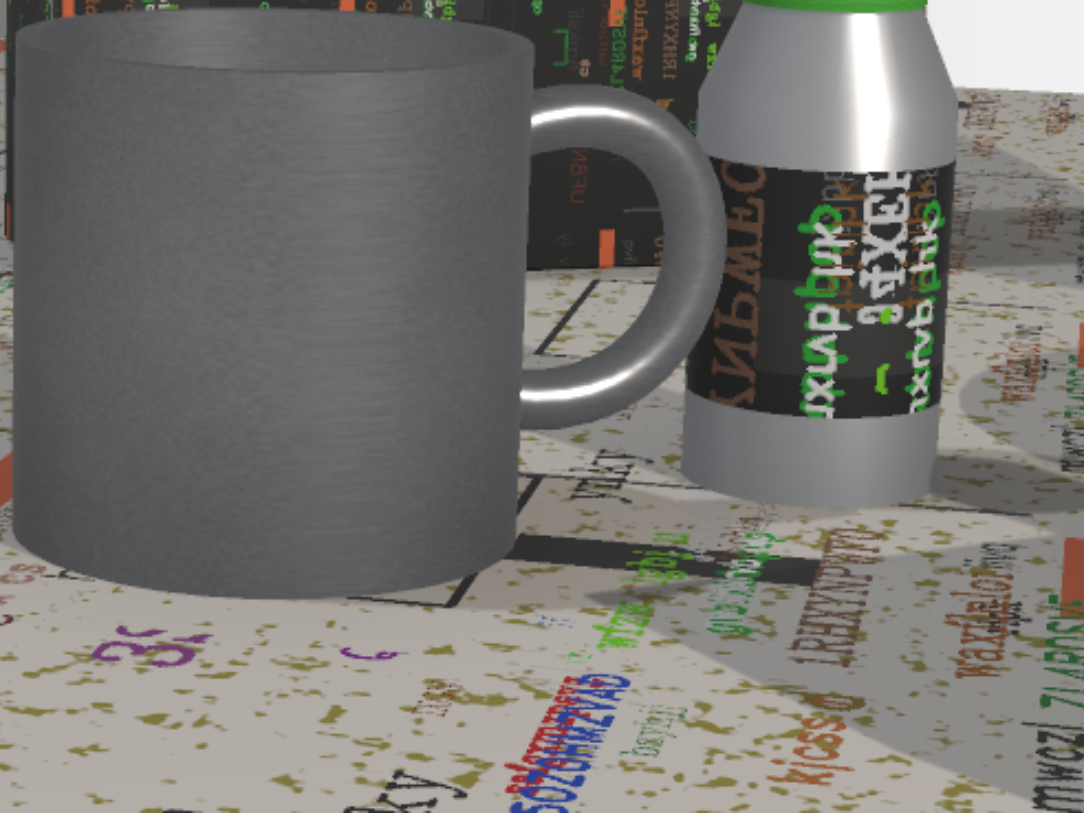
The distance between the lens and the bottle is 54.6 centimetres.
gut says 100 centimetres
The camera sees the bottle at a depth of 54.6 centimetres.
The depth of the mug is 49 centimetres.
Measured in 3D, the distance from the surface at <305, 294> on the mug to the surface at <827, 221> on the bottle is 10.2 centimetres.
